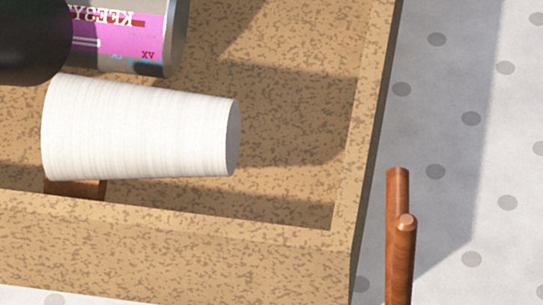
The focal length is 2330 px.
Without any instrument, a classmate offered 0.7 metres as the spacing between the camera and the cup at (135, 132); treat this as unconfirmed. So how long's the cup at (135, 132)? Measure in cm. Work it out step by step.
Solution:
Depth ≈ 138.2 cm
Opposite edges: (42, 127), (240, 127)
Size in the image = 240 − 42 = 198 px
Physical size = depth × size in the image / focal length = 138.2 × 198 / 2330 = 11.7 cm
